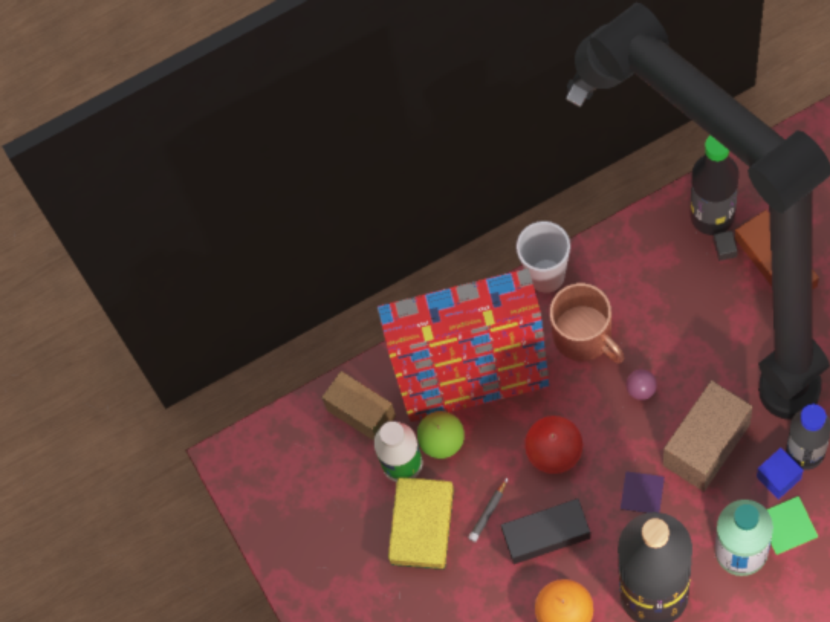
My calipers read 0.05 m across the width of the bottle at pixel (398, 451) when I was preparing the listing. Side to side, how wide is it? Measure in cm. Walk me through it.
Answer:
True span ≈ 5.0 cm (your figure)
No estimate is needed, so the answer is 5.0 cm.
